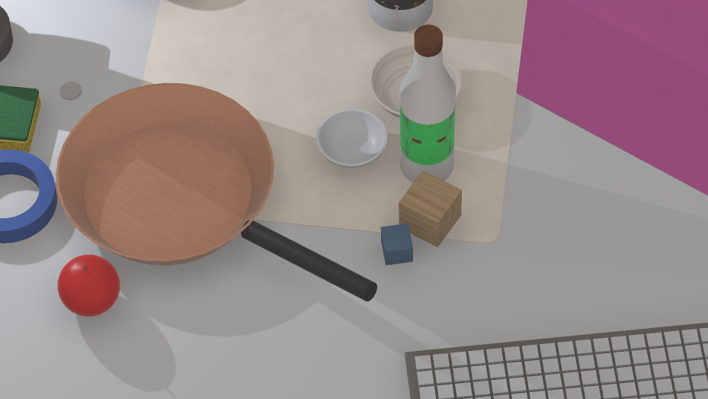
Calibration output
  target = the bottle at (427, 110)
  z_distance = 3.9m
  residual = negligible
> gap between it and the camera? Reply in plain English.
3.9m from the camera.
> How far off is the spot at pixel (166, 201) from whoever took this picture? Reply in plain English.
Depth: 4m.
